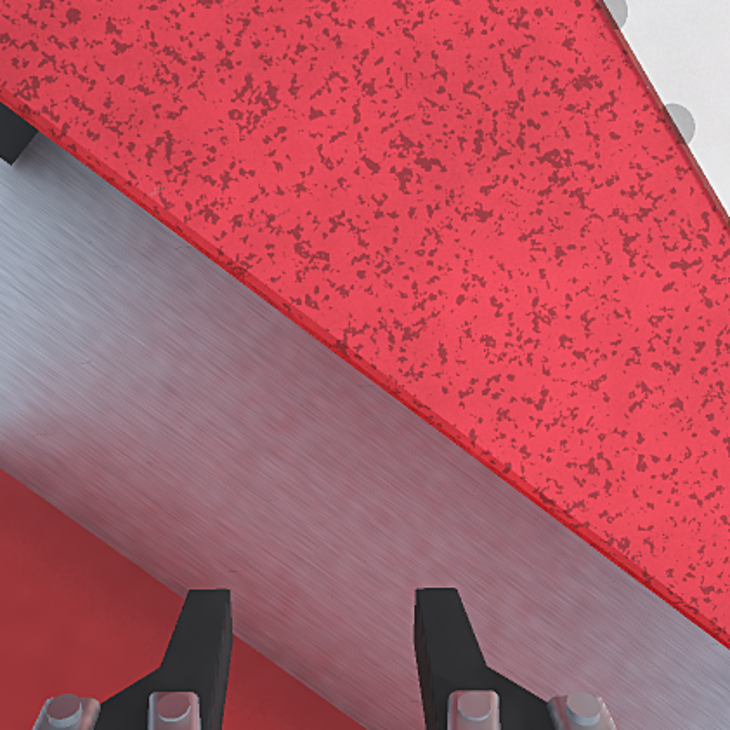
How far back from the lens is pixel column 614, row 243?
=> Approx. 23 centimetres.
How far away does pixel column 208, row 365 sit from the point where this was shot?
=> Approx. 105.1 centimetres.
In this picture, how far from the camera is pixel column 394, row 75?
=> Approx. 21.9 centimetres.
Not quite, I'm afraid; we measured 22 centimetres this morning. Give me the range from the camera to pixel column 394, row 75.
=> 22 centimetres.
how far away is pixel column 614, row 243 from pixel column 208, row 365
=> Approx. 86.4 centimetres.
